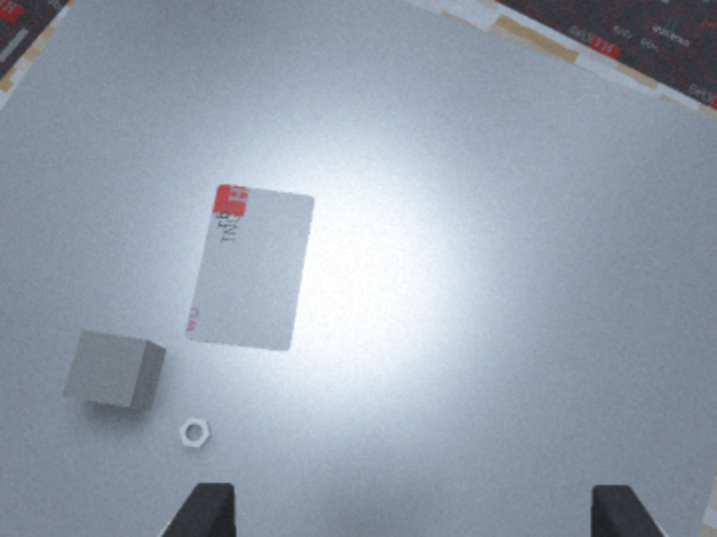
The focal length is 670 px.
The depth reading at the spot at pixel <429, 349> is 0.343 meters.
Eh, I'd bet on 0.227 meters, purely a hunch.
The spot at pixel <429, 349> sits 0.343 meters from the camera.
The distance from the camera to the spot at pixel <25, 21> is 1.181 meters.
